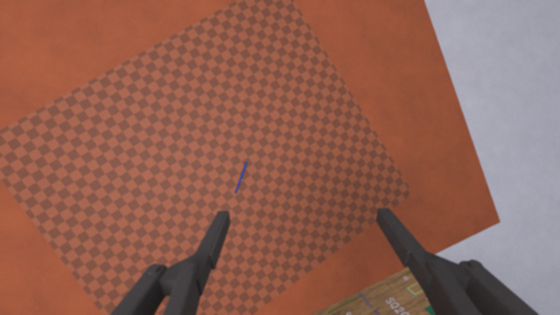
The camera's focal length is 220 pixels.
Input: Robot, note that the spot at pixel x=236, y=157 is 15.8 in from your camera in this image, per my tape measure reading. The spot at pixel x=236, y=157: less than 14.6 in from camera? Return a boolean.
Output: false
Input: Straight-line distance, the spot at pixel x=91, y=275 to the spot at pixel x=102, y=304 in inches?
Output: 2.1 in
